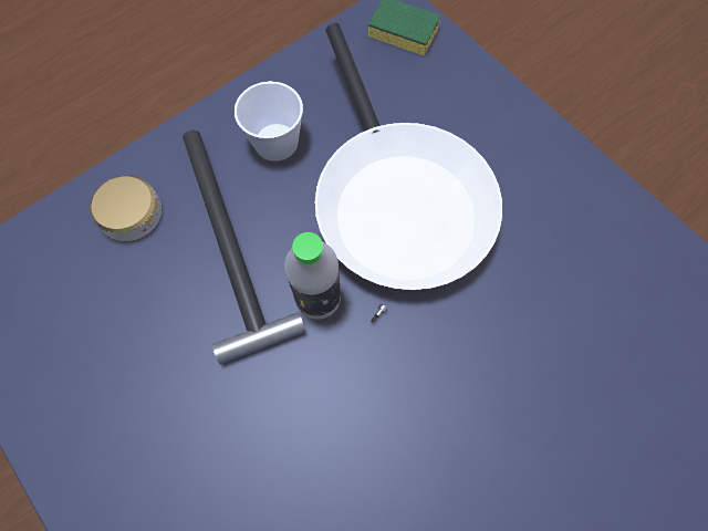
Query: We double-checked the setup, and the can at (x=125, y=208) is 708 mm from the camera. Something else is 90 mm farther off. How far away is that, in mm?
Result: 798 mm
